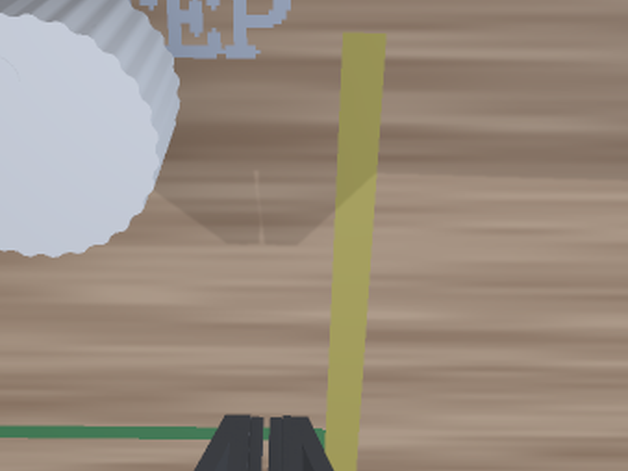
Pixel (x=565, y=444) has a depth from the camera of 0.185 metres.
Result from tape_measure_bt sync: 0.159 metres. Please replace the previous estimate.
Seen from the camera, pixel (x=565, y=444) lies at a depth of 0.159 metres.
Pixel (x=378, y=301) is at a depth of 0.14 metres.
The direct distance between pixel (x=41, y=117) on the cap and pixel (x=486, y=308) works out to 0.086 metres.
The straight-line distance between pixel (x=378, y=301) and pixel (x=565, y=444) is 0.053 metres.
